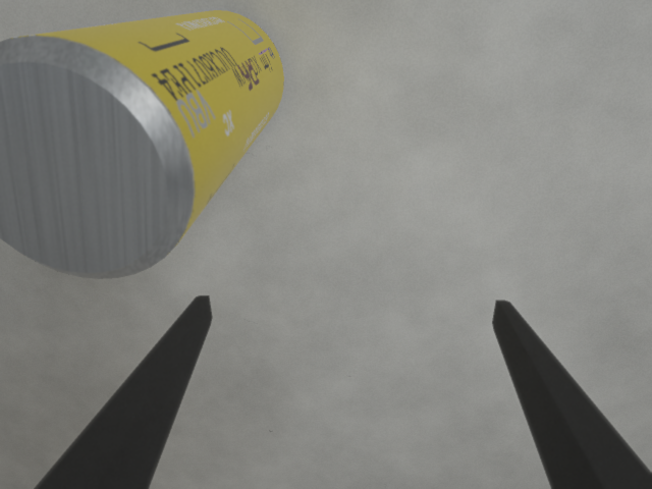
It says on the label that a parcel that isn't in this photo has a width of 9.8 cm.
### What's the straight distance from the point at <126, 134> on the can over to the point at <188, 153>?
1.2 cm.

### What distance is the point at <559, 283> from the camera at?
25.4 cm.

